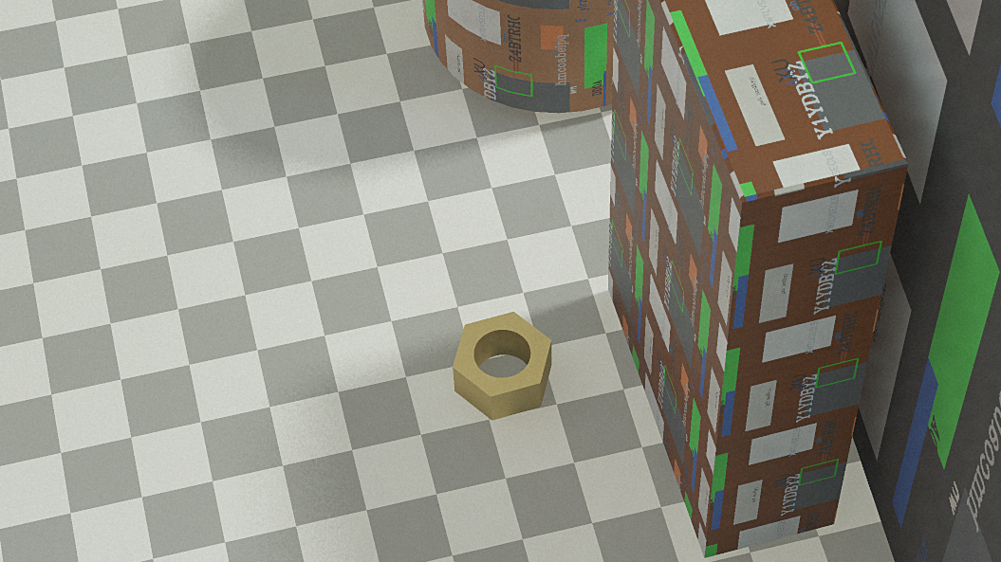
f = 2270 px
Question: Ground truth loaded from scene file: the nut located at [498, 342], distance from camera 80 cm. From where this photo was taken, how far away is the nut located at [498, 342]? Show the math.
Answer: Depth = 80.0 cm (your figure)
There's nothing to calculate: the depth is 80.0 cm.
